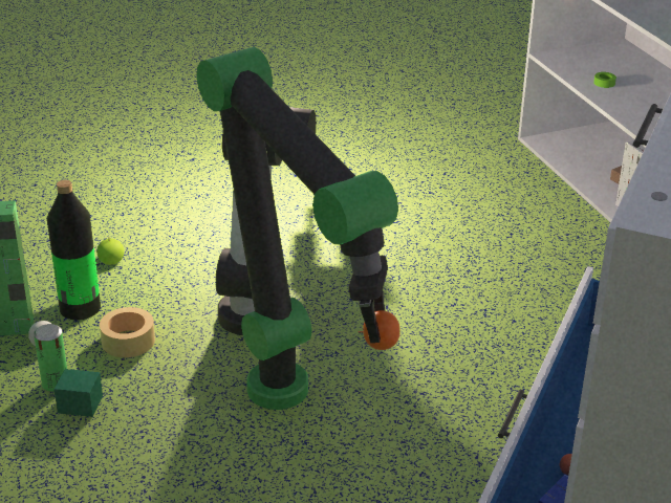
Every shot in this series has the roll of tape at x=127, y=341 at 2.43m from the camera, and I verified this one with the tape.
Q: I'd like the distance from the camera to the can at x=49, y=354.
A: ~2.3m
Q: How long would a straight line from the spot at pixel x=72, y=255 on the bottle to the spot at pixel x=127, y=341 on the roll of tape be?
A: ~0.22m
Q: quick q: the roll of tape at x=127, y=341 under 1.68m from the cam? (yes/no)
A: no
